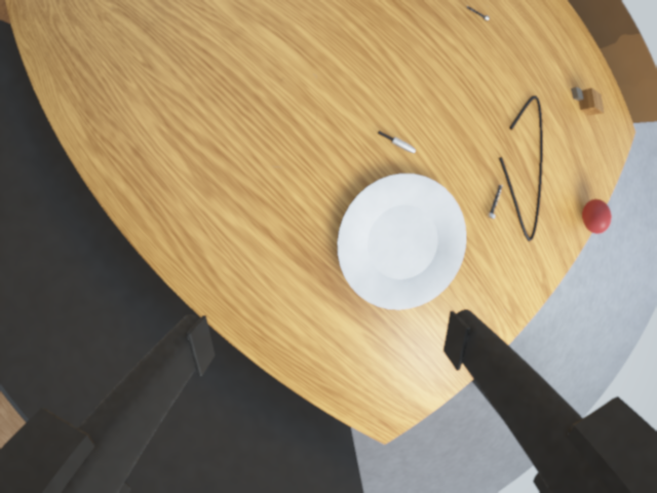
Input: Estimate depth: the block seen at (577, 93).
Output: Somewhere near 9.6 in.
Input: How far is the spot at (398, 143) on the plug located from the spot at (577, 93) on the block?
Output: Around 14.2 in.
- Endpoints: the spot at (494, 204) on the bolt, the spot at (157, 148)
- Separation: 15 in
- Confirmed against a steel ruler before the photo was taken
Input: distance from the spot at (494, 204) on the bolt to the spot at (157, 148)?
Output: I get 15 in.
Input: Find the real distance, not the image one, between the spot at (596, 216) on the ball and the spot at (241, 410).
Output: Straight line: 22.3 in.
